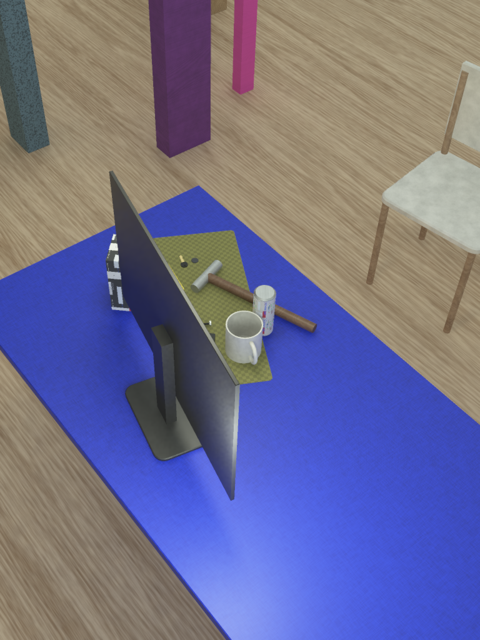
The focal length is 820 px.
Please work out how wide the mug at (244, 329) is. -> Roughly 0.08 m.
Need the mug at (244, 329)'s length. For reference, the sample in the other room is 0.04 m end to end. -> close to 0.12 m
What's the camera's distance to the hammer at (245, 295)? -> Somewhere near 2.07 m.
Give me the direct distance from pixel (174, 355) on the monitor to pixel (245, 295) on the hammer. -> roughly 0.46 m
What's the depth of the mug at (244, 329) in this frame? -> Approximately 1.99 m.
